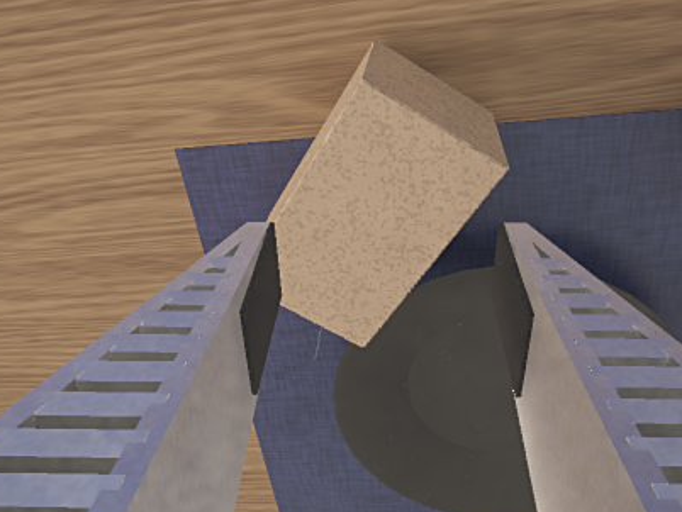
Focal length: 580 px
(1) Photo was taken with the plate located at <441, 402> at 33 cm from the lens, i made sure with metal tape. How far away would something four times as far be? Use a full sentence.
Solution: It works out to 132 cm.
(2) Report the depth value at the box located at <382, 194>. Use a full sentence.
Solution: The distance between the lens and the box located at <382, 194> is 20.3 cm.
